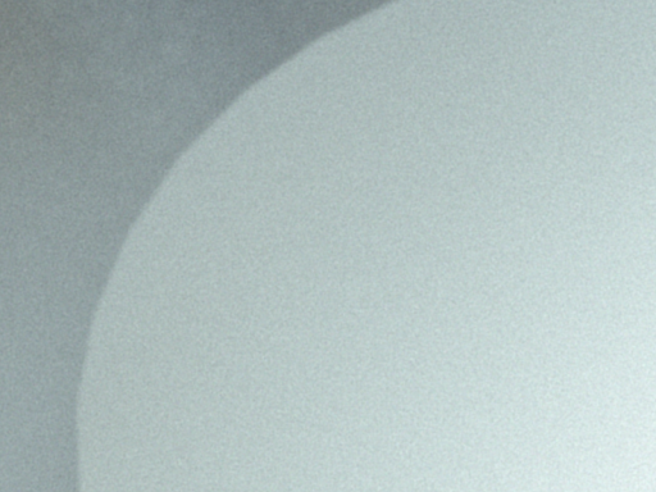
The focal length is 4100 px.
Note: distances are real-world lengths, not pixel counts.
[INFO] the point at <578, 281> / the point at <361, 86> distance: 4.9 centimetres
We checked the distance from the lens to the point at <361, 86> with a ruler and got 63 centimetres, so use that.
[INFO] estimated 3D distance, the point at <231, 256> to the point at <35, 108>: 3.8 centimetres
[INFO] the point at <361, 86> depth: 63 centimetres
